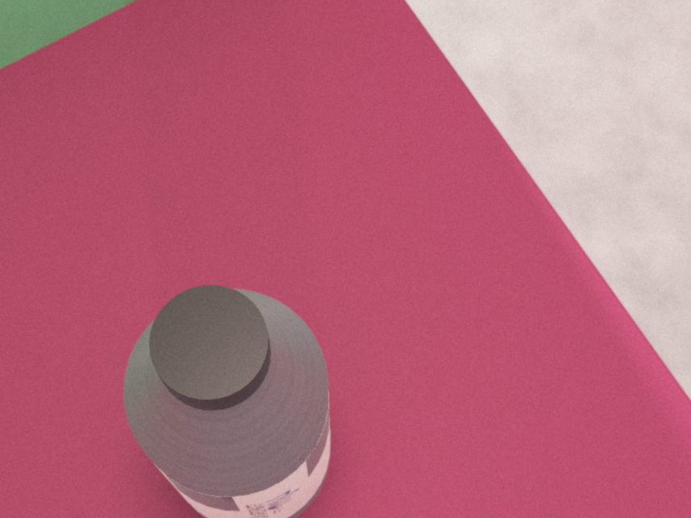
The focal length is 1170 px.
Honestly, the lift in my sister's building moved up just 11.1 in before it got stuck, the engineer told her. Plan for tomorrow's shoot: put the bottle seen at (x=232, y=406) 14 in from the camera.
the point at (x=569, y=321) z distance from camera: 18.3 in.
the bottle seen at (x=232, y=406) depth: 11.9 in.
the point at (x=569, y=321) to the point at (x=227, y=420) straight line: 7.7 in.
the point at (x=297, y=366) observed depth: 12.9 in.
